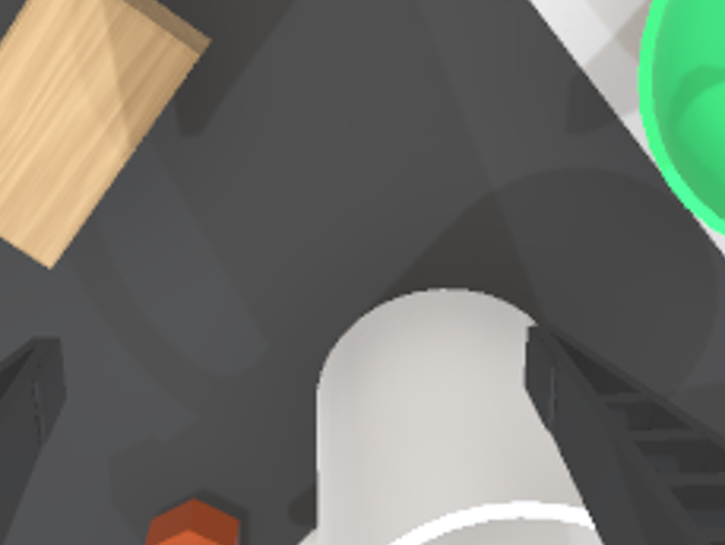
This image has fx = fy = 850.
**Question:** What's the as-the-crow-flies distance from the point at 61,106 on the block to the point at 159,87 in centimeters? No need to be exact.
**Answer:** 2 cm.

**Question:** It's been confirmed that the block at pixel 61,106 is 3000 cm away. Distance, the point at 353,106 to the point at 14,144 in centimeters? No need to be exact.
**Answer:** 8 cm.

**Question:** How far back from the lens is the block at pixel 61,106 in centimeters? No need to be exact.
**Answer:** It looks closer to 18 cm, so I'd double-check that 3000 cm.

